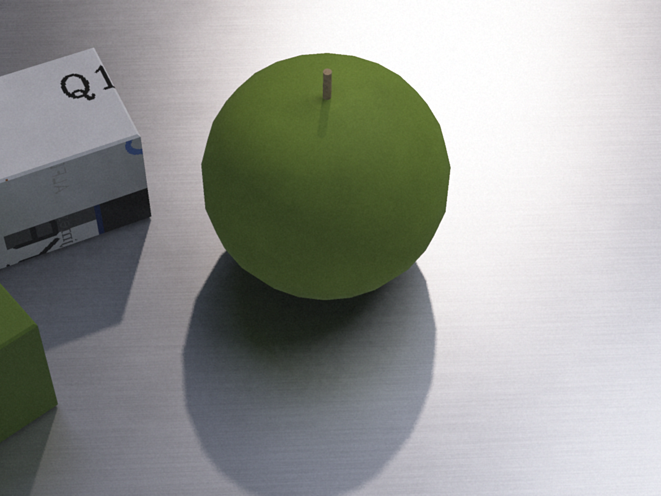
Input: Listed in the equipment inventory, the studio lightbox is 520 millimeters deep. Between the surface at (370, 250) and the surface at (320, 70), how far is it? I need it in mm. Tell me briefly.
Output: 55 millimeters
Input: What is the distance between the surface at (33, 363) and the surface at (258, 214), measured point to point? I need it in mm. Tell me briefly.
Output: Estimated: 76 millimeters.
